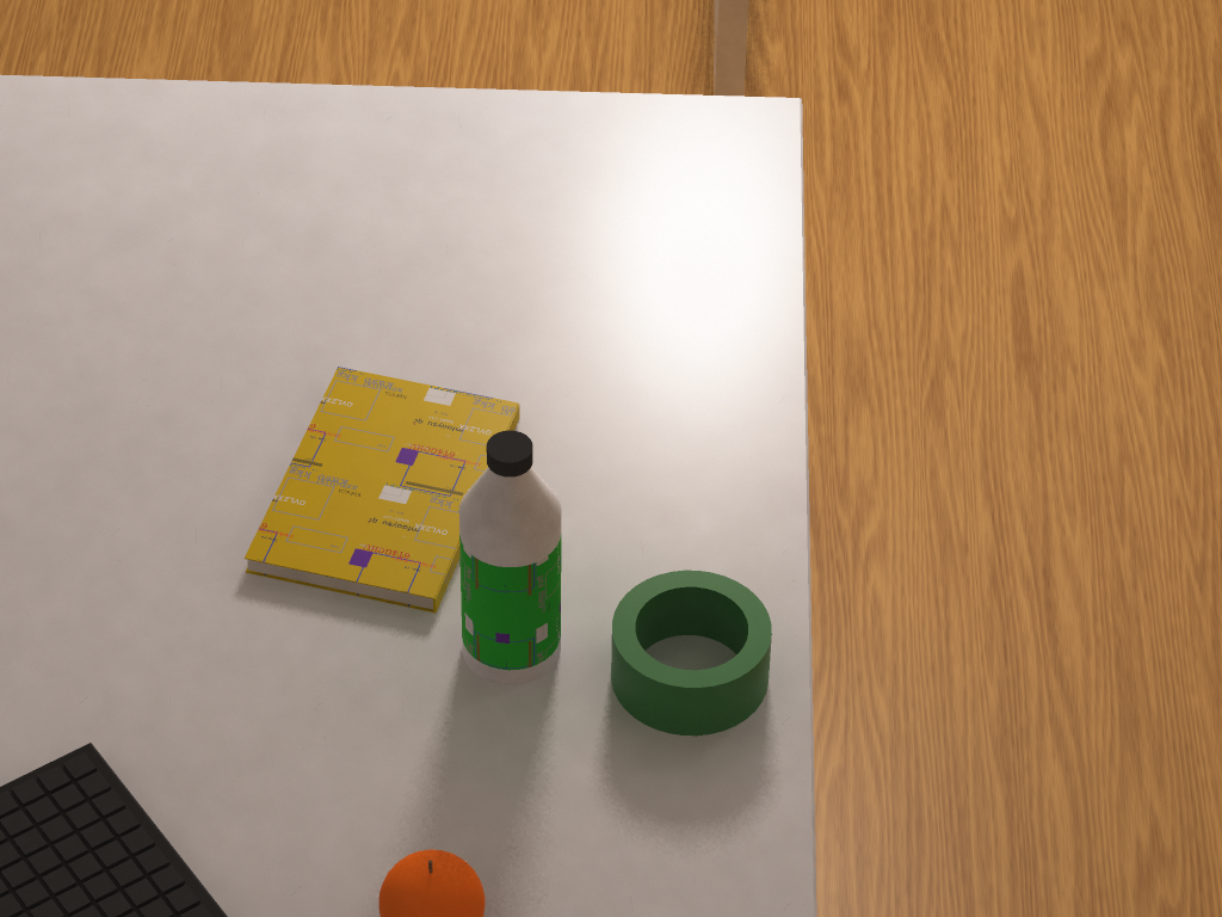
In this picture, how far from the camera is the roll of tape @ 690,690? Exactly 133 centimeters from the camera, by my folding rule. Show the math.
Distance = 133.0 cm (your figure)
No estimate is needed, so the answer is 133.0 cm.
